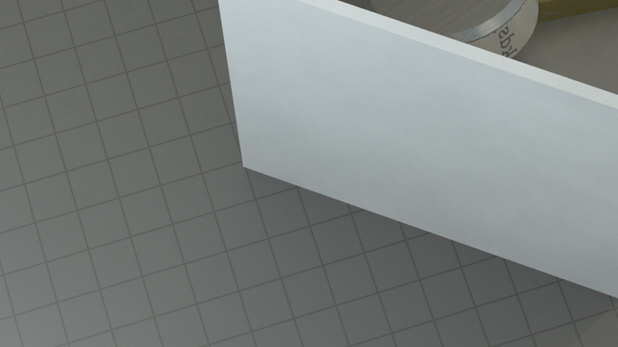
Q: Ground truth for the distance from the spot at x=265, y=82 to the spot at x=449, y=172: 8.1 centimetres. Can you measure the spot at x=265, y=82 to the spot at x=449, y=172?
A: 8.1 centimetres
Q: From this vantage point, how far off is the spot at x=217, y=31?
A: 81.2 centimetres
